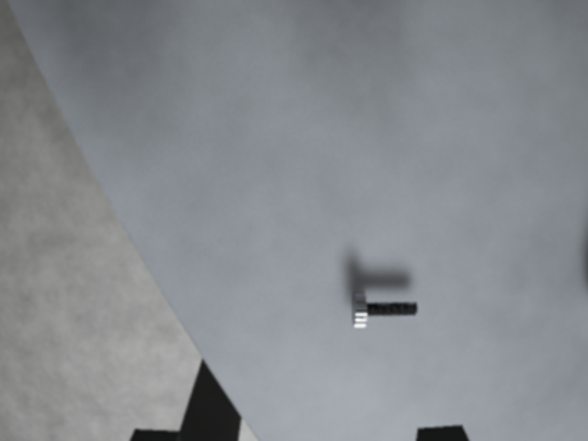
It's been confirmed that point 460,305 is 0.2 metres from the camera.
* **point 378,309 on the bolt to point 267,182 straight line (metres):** 0.068
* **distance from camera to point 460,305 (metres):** 0.2
